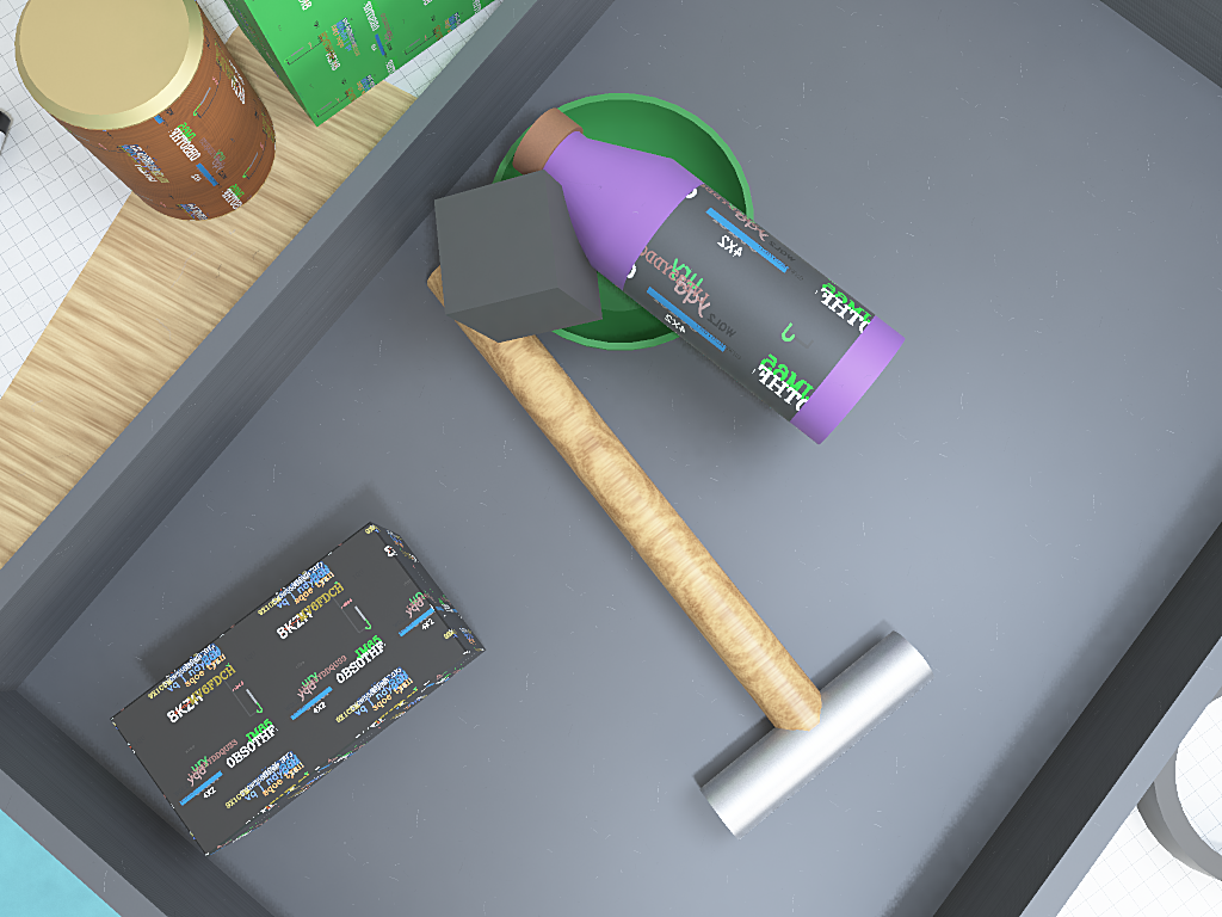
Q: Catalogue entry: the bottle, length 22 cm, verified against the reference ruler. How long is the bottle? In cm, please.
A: According to the information above, 22 cm.
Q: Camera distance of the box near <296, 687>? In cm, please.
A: Depth: 58.9 cm.
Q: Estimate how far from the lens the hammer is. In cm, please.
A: 65.2 cm from the camera.
